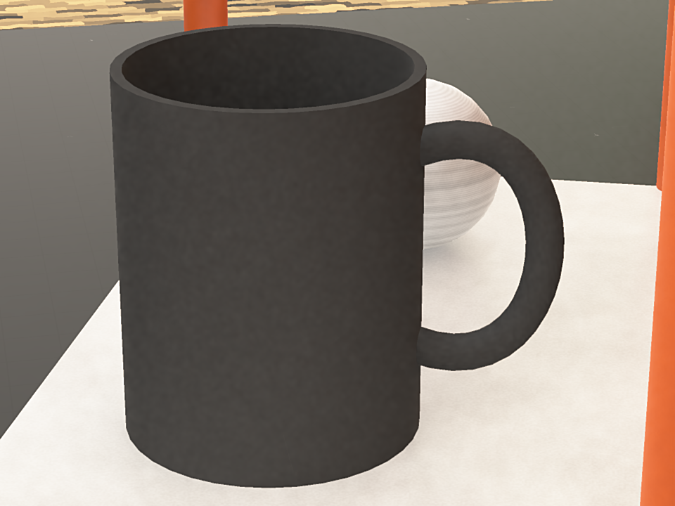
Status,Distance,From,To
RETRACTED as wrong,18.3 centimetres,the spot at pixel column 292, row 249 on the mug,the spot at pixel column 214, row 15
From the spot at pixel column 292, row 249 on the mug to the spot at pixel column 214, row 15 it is 25 centimetres.
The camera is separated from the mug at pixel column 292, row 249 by 45.1 centimetres.
